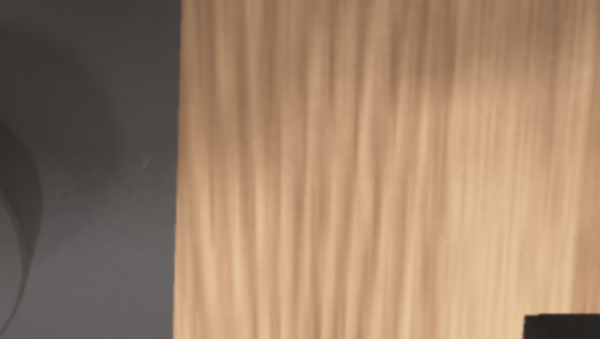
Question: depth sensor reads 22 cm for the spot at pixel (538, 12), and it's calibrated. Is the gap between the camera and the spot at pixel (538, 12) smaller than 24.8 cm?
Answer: Yes

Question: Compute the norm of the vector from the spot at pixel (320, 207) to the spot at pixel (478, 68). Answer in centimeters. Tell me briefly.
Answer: Straight line: 4.6 cm.

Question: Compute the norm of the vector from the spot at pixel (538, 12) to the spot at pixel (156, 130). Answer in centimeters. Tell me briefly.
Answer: I get 8.5 cm.

